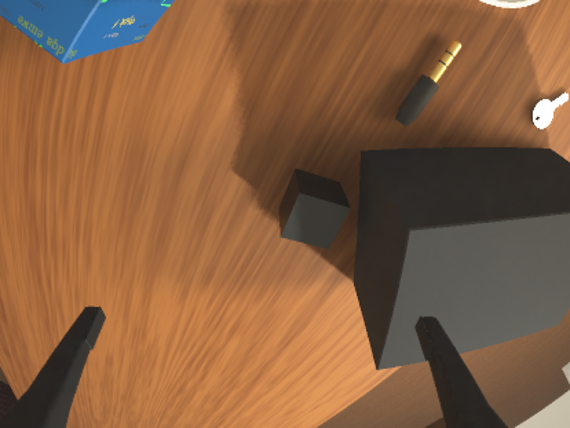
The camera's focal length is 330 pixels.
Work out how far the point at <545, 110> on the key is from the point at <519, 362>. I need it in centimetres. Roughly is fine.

roughly 245 cm

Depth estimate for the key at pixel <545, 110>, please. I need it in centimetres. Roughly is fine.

18 cm or so.

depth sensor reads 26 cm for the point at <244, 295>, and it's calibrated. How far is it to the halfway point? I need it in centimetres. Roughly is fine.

Going by the figure you gave, it's 13 cm.

